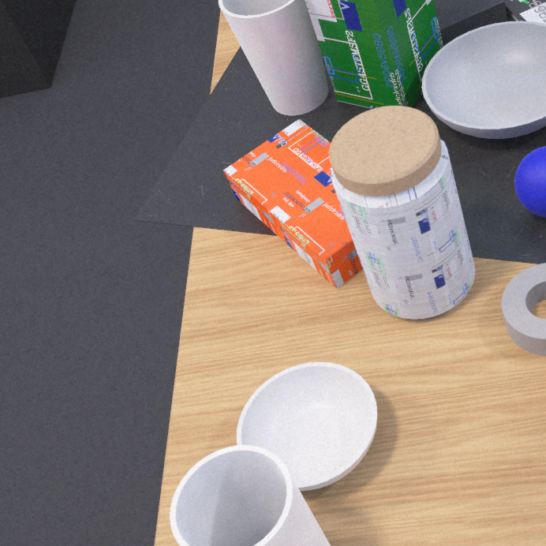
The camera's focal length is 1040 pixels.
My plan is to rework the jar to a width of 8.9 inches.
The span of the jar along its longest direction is 5.8 inches.
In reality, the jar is 2.8 inches wide.
